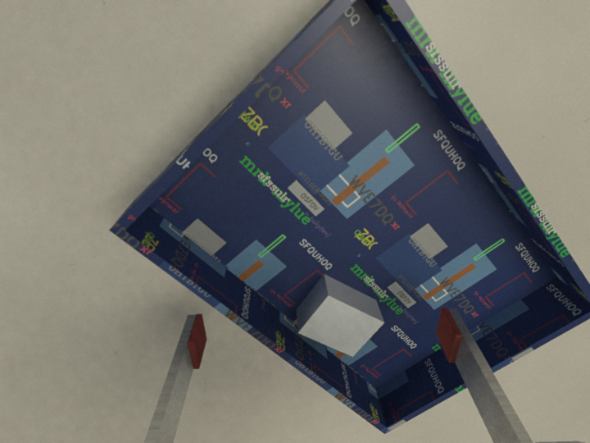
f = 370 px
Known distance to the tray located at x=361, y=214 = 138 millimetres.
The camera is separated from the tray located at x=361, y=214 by 138 millimetres.
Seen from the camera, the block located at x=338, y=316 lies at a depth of 142 millimetres.
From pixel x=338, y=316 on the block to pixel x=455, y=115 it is 82 millimetres.
